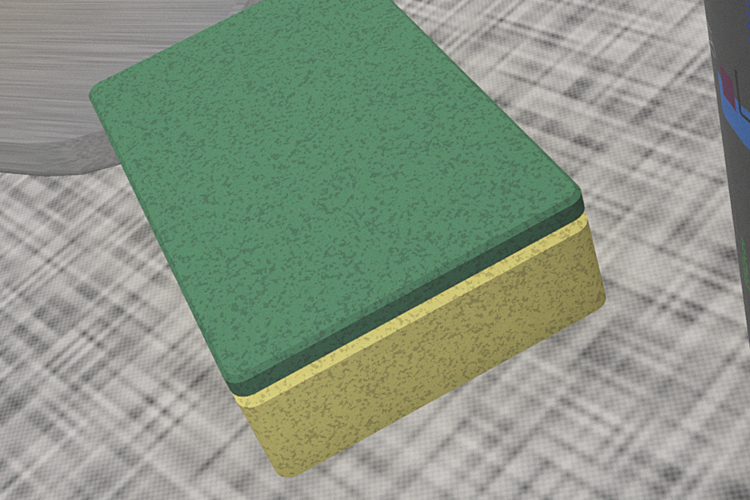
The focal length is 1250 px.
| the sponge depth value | 0.241 metres |
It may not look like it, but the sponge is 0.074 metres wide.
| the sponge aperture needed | 0.074 metres |
